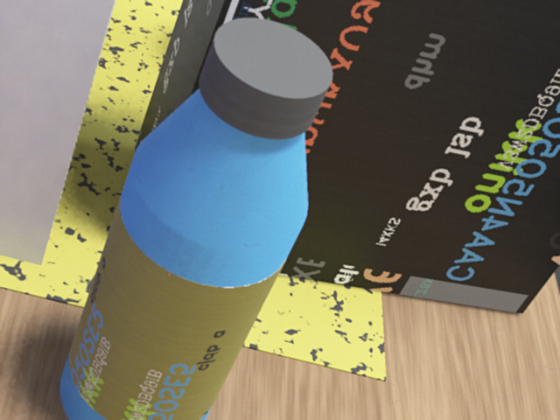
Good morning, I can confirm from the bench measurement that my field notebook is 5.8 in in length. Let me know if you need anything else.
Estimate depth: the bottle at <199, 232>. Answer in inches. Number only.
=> 10.4
